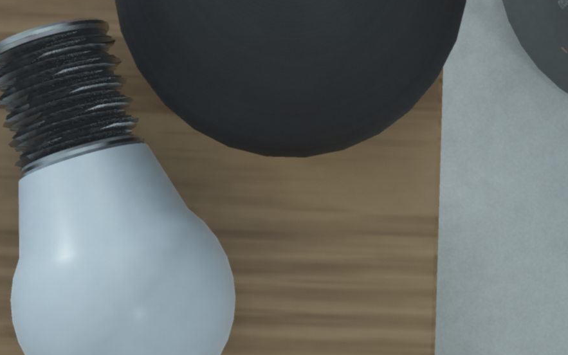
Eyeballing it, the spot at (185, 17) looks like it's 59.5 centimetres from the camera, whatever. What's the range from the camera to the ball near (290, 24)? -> It's roughly 26.4 centimetres from the lens.
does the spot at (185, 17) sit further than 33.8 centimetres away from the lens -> No.
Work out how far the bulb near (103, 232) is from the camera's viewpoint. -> 28.5 centimetres.
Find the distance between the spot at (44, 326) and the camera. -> Its depth is about 28.5 centimetres.
